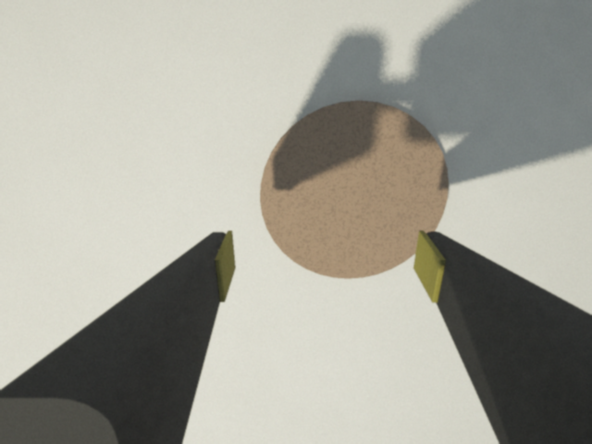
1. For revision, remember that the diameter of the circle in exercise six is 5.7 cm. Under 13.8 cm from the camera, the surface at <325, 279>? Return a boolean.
false
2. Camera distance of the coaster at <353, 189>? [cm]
about 18.4 cm
